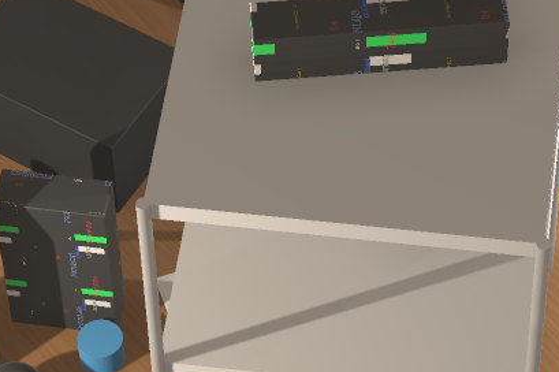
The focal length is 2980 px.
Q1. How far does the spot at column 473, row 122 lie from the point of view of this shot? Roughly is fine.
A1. Roughly 208 centimetres.

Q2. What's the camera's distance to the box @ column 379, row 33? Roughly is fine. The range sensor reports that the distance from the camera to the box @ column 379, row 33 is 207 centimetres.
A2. 207 centimetres.

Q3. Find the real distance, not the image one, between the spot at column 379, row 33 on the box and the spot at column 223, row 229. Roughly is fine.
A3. Roughly 27 centimetres.

